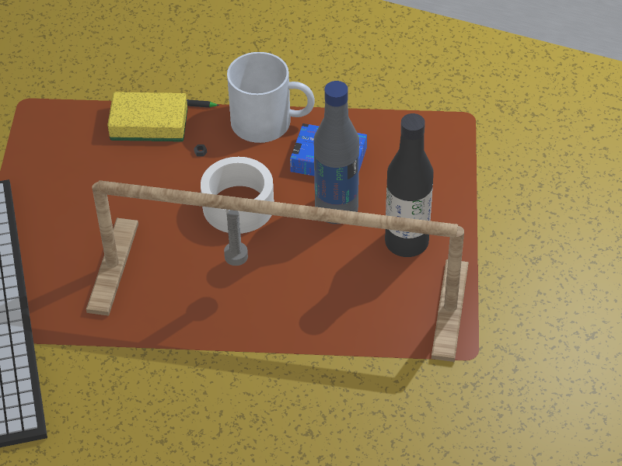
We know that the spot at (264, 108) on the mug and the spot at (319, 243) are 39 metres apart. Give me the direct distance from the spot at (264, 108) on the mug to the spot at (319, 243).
I think there's been a mix-up: it looks like 0.22 metres, not 39 metres.
